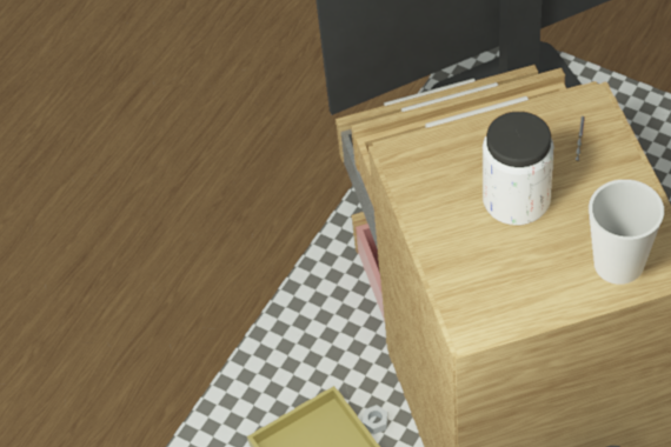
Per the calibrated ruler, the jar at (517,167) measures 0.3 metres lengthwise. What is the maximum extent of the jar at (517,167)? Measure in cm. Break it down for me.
Actual size ≈ 30.0 cm (given)
Answer: 30.0 cm
